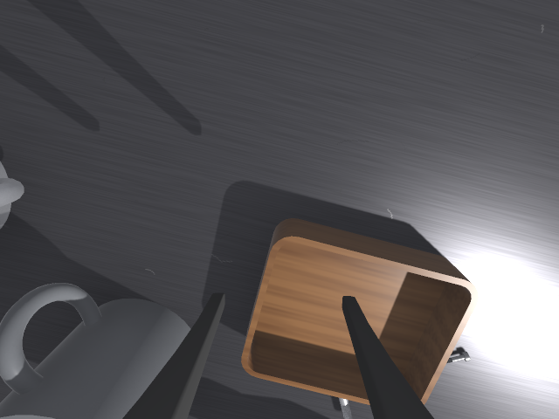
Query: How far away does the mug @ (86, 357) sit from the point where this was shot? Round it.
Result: The depth is 17 centimetres.
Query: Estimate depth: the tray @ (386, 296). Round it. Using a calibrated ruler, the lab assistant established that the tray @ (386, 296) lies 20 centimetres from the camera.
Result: That's 20 centimetres.
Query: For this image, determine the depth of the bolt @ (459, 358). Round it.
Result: Depth: 21 centimetres.
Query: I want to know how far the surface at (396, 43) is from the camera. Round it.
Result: It's 16 centimetres away.
